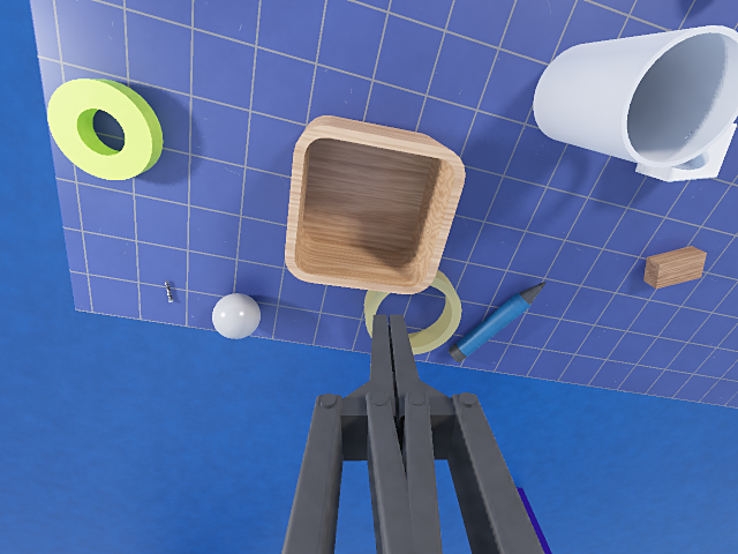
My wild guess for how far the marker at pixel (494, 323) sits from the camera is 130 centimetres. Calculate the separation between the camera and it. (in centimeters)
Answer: 37.4 centimetres
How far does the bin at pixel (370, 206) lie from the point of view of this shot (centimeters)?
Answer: 31.8 centimetres
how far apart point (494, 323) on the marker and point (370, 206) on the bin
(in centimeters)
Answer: 17.8 centimetres
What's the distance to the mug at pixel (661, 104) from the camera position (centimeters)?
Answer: 24.9 centimetres
